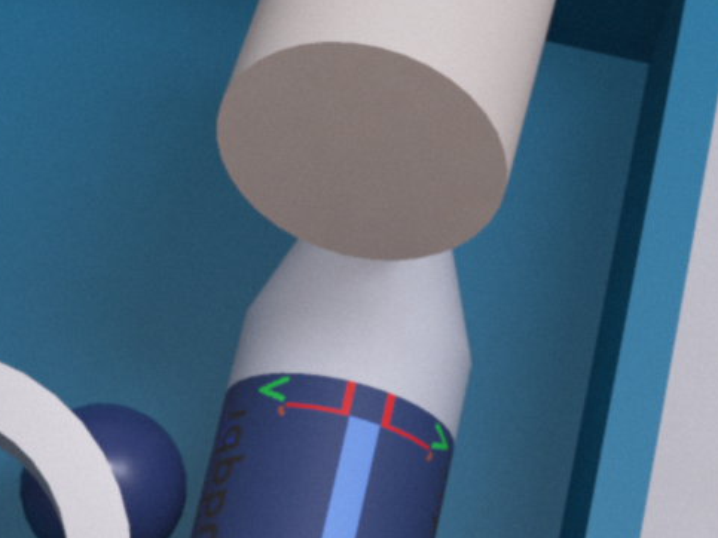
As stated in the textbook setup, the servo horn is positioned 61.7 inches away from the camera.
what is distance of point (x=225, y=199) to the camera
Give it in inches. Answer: Estimated at 30.1 inches.
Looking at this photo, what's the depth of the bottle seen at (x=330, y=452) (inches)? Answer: Maybe 26.5 inches.
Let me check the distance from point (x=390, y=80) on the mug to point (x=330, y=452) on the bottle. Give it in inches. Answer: That's roughly 4.3 inches.
